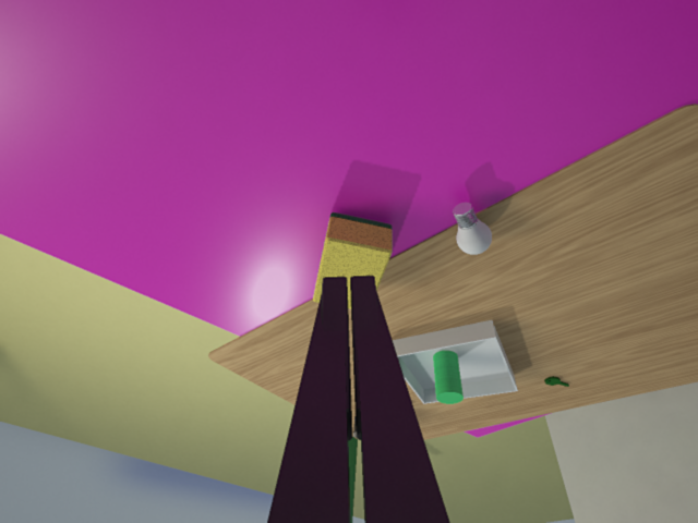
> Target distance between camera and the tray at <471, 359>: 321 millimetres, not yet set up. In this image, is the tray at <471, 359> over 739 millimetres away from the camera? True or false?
False.
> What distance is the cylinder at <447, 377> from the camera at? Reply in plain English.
The cylinder at <447, 377> sits about 473 millimetres away.
